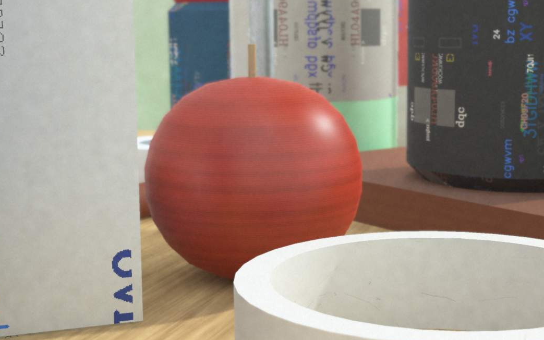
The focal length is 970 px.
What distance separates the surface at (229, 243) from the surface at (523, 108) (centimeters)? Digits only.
12.6
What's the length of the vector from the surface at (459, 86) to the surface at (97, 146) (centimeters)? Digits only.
15.2
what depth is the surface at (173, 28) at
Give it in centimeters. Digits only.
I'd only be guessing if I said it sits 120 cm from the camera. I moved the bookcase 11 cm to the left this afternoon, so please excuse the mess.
60.8
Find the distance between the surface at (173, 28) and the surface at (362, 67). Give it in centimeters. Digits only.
17.4
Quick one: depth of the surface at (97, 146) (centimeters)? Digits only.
24.8
